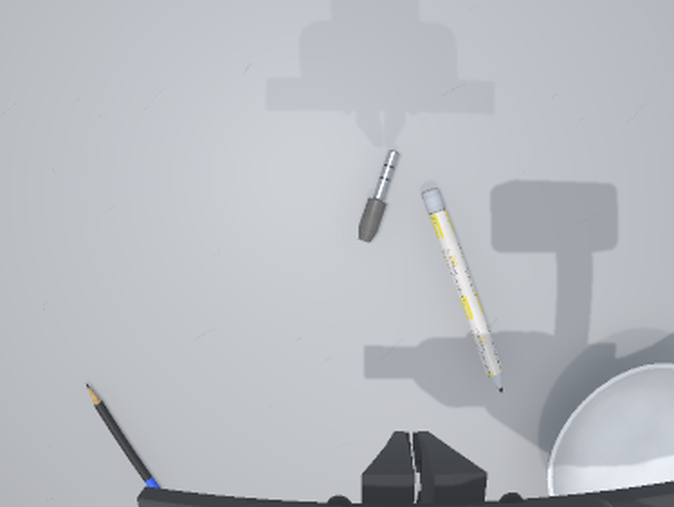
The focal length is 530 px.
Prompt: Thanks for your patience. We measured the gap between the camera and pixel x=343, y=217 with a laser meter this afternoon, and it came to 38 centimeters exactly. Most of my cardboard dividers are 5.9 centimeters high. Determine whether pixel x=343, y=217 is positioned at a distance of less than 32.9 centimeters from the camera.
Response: nope

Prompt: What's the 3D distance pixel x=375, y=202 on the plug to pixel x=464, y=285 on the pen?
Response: 8.6 centimeters

